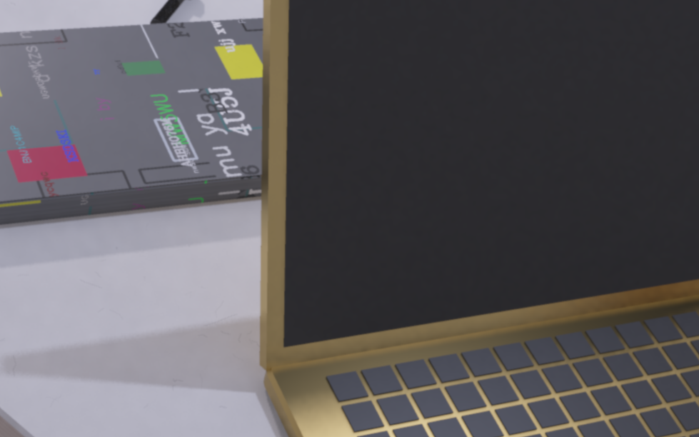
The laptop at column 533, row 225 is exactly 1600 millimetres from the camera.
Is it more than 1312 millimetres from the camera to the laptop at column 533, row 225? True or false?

true

